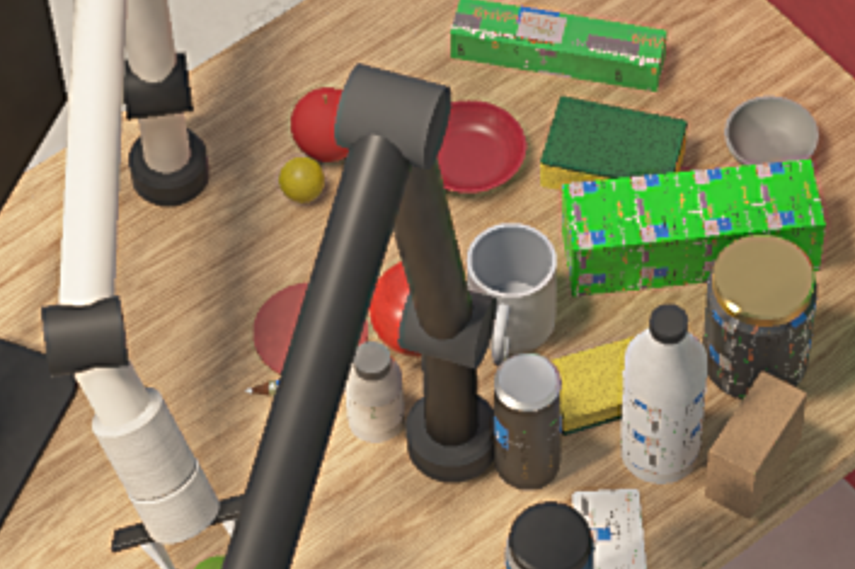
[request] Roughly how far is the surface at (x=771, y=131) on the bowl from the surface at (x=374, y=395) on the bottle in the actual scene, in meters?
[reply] roughly 0.47 meters
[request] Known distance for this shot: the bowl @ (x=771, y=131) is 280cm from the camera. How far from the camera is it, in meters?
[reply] 2.8 meters
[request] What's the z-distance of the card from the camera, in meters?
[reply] roughly 2.57 meters
